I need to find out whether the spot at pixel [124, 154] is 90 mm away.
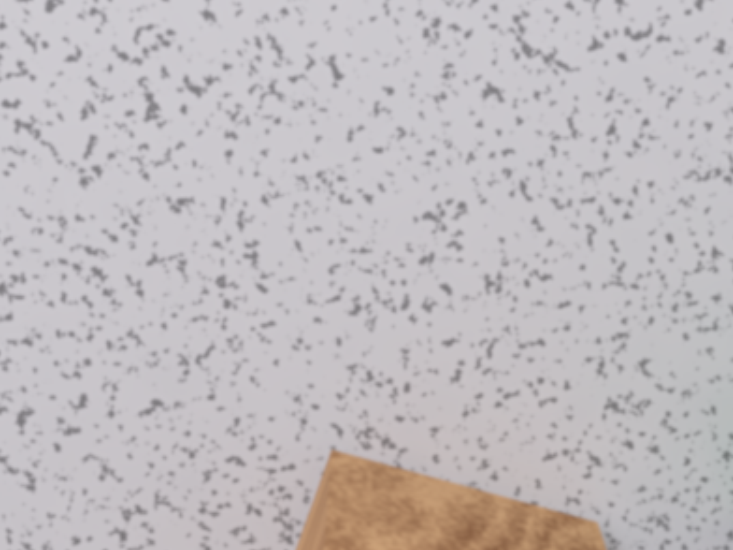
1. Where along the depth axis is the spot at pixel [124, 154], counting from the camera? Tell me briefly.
Around 154 mm.
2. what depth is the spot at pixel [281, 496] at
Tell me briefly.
Approximately 173 mm.
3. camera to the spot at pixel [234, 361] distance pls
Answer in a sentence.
It's 165 mm away.
